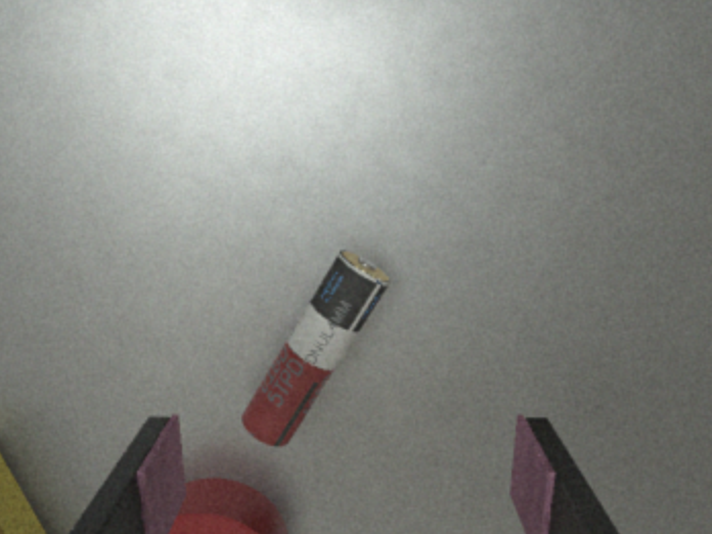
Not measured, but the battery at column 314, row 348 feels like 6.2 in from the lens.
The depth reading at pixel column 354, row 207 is 7.2 in.
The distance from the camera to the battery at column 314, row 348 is 6.8 in.
